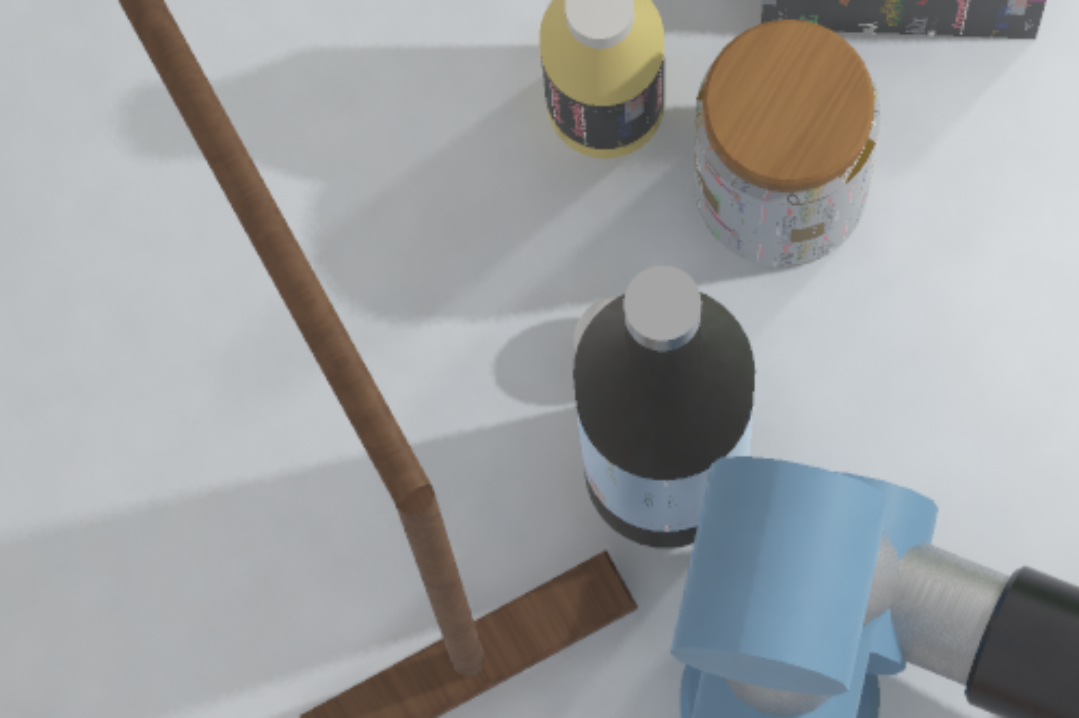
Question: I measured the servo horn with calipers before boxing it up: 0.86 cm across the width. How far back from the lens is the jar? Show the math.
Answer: Physical span ≈ 8.0 cm
Edges: (695, 143), (876, 143)
Apparent span = 876 − 695 = 181 px
Focal length ≈ 3940 px
Distance from the camera = focal length × physical span / apparent span = 3940 × 8.0 / 181 = 174.1 cm
